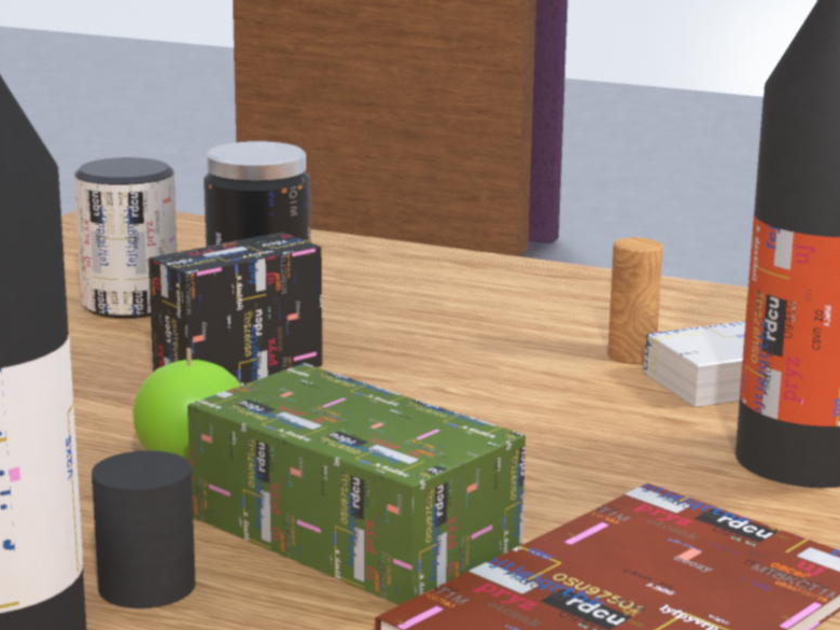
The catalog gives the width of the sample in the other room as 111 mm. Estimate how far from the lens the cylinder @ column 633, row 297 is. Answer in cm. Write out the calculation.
Actual size ≈ 3.4 cm
Edges: (611, 299), (659, 302)
Apparent size = sqrt((659 - 611)^2 + (302 - 299)^2) = 48 px
Focal length ≈ 1680 px
Depth = focal length * actual size / apparent size = 1680 * 3.4 / 48 = 119.0 cm
